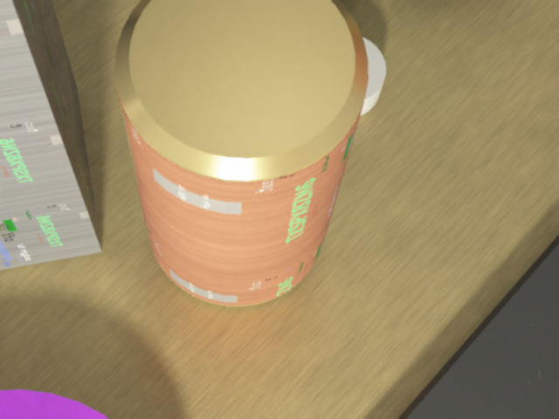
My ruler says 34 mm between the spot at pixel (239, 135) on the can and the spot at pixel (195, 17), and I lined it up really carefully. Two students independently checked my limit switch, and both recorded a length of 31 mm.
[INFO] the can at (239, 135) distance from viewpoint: 227 mm
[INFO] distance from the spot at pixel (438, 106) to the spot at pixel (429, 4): 45 mm
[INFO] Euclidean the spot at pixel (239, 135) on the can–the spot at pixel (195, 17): 34 mm
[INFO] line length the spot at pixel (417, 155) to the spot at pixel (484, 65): 48 mm
